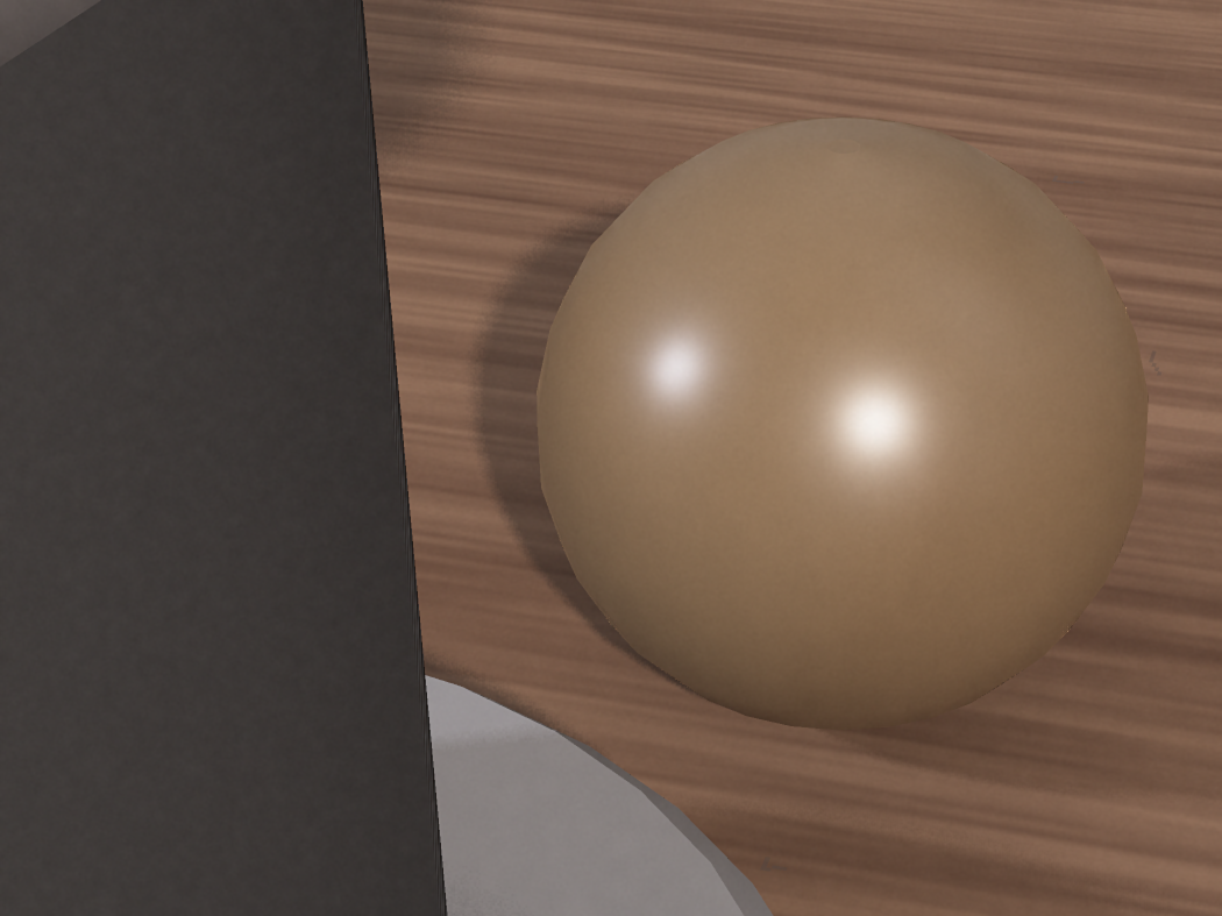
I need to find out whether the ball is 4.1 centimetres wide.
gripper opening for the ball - 6.4 centimetres
